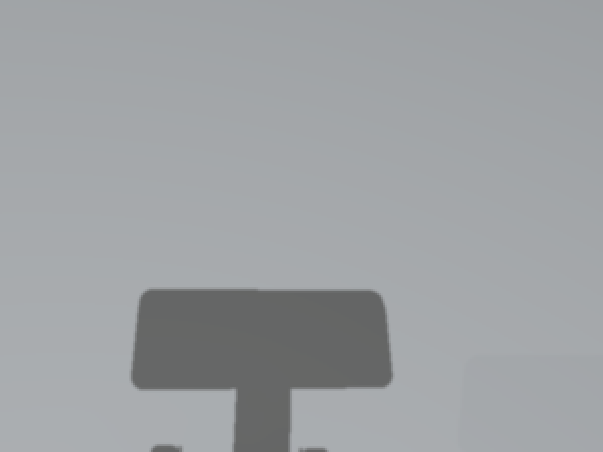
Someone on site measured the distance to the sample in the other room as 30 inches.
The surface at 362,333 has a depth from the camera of 7.9 inches.
